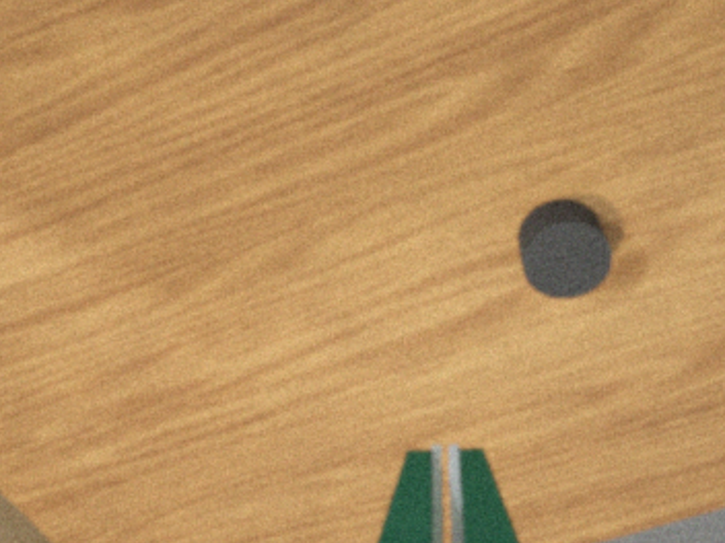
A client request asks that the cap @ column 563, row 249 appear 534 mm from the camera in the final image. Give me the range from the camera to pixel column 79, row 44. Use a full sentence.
Pixel column 79, row 44 has a depth from the camera of 384 mm.
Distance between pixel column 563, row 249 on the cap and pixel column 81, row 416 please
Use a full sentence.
Pixel column 563, row 249 on the cap and pixel column 81, row 416 are 338 mm apart.
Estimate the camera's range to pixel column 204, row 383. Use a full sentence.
Relative to the camera, pixel column 204, row 383 sits at a depth of 498 mm.
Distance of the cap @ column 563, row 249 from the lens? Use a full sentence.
The cap @ column 563, row 249 sits 387 mm from the camera.
